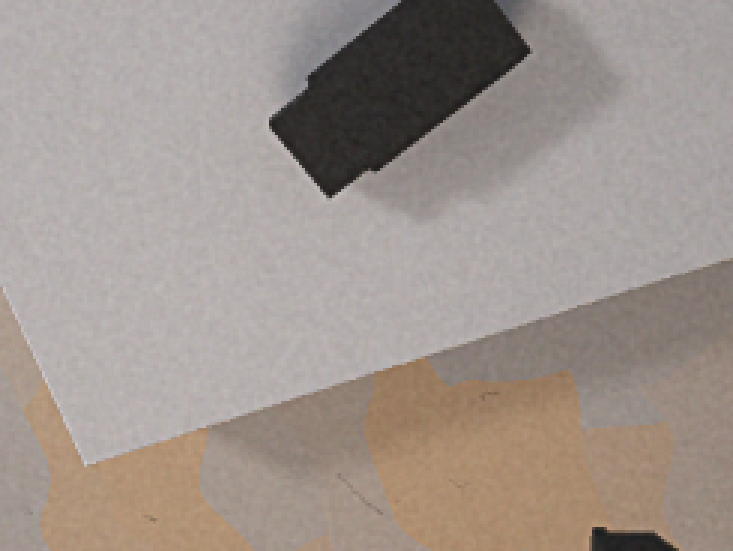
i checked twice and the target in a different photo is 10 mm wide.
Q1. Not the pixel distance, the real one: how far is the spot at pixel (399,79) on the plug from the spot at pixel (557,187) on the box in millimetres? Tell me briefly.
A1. It comes to 51 mm.

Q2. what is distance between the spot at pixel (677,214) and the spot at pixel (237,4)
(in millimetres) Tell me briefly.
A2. The distance is about 109 mm.

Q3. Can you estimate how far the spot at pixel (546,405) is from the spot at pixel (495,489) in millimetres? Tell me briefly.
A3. Somewhere around 30 mm.

